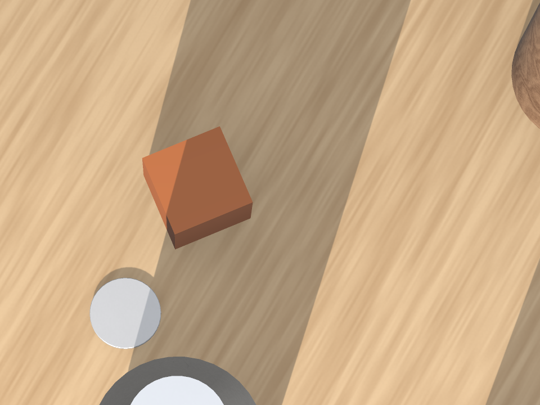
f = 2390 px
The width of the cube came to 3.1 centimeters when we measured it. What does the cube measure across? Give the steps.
Real size = 3.1 cm (as stated)
No estimate is needed, so the answer is 3.1 cm.
